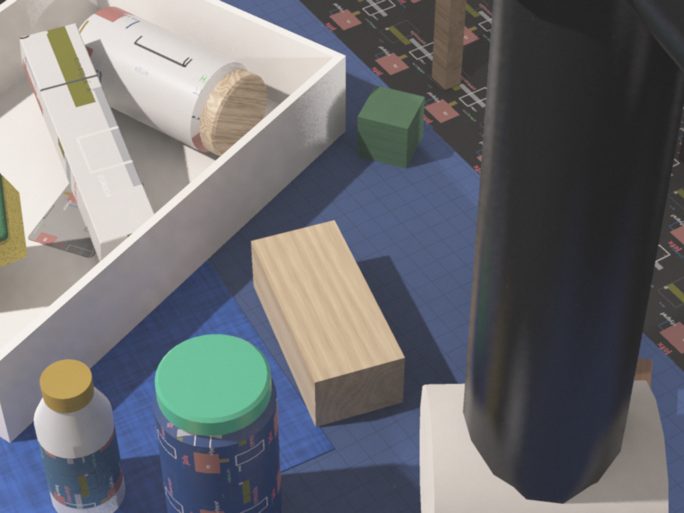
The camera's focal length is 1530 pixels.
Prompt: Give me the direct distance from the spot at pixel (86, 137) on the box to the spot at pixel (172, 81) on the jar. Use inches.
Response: about 3.3 inches

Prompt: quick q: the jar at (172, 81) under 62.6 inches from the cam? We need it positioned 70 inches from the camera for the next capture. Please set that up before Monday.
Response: yes

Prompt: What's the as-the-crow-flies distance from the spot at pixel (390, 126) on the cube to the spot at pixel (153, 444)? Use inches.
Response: about 12.5 inches

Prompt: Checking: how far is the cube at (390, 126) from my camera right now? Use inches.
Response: about 45.9 inches

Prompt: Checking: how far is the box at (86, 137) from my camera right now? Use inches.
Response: about 43.9 inches

